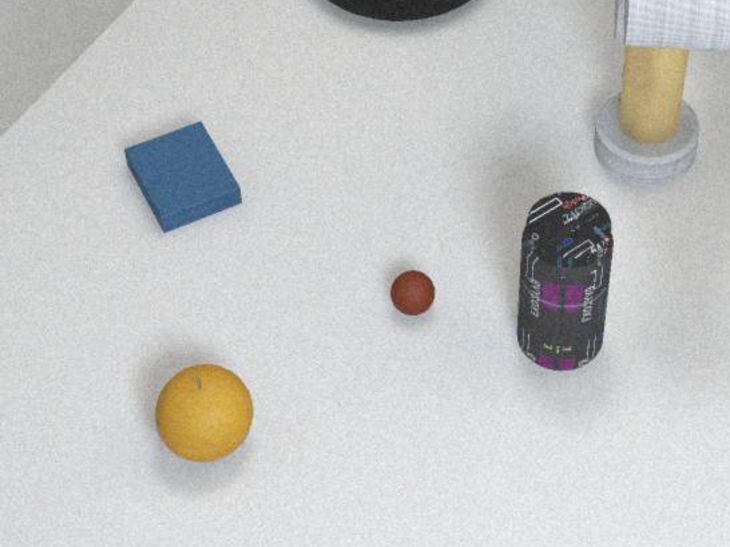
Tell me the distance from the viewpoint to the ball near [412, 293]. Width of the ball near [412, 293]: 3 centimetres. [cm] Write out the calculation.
Real span = 3.0 cm (your figure)
Edges: (397, 308), (428, 277)
Span in pixels = √((428 − 397)² + (308 − 277)²) = 44 px
Focal length ≈ 1720 px
Depth = focal length × real span / span in pixels = 1720 × 3.0 / 44 = 117.3 cm
